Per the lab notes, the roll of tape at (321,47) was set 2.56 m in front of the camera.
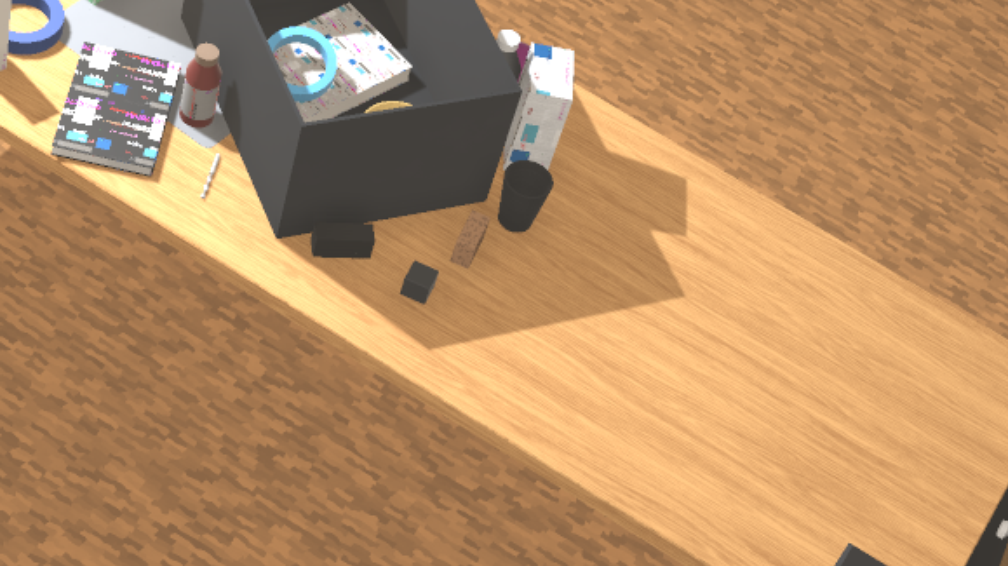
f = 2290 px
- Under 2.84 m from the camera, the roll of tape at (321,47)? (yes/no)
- yes
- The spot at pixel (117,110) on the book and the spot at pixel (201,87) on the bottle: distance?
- 0.1 m
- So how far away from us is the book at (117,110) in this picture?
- 2.49 m
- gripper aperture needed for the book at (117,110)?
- 0.11 m
